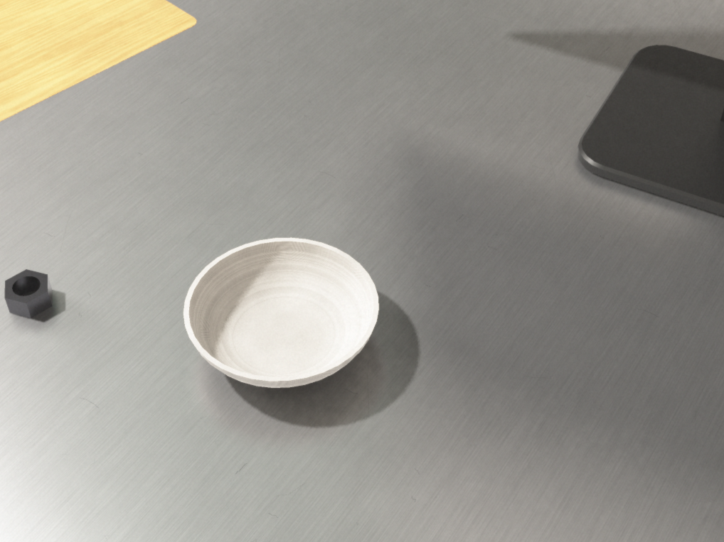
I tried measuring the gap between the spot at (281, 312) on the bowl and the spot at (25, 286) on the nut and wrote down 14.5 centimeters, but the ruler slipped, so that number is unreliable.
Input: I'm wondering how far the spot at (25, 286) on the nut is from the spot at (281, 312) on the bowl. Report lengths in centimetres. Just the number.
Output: 16.1
